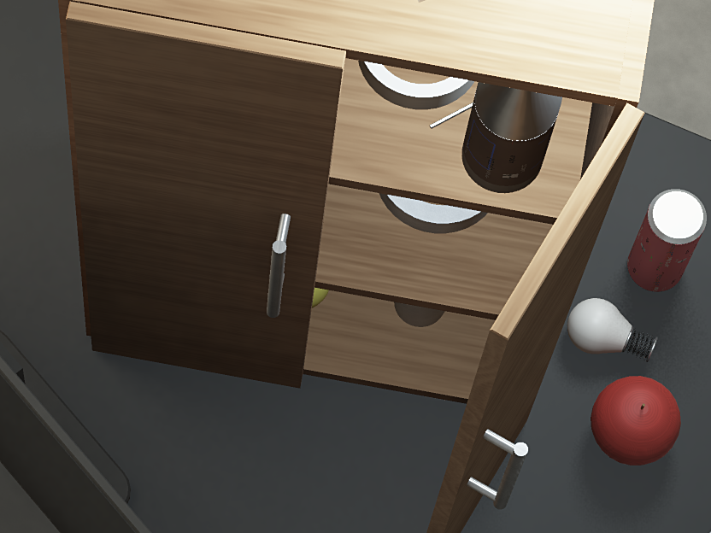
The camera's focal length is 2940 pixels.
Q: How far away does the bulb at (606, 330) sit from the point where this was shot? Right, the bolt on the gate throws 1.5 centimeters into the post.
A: Roughly 267 centimeters from the viewpoint.
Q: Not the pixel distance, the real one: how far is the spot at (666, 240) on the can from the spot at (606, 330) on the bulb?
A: ~11 centimeters
